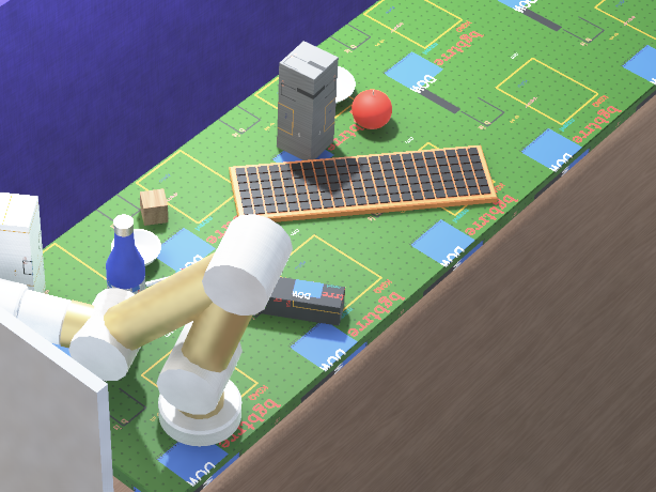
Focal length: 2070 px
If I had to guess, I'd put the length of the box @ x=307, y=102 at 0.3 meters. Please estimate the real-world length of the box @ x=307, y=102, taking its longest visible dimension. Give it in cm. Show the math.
Distance ≈ 348.1 cm
Endpoints: (303, 159), (309, 44)
Size in pixels = √((309 - 303)² + (159 - 44)²) = 115 px
Real size = distance × size in pixels / focal length = 348.1 × 115 / 2070 = 19.3 cm
